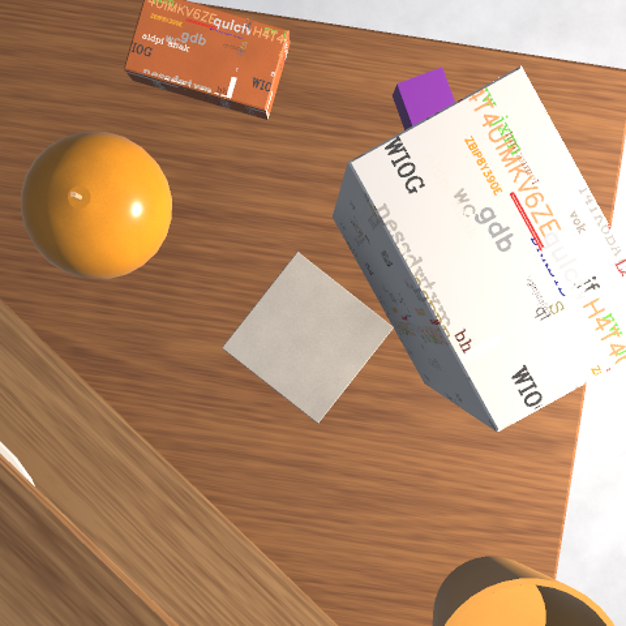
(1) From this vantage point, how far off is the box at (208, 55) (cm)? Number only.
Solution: 41.8
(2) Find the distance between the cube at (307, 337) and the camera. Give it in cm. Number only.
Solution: 38.5
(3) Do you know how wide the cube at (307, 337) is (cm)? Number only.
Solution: 5.8
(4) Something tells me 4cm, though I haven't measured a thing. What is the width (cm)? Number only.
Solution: 5.8
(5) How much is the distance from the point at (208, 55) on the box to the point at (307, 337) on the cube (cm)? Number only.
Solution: 15.5
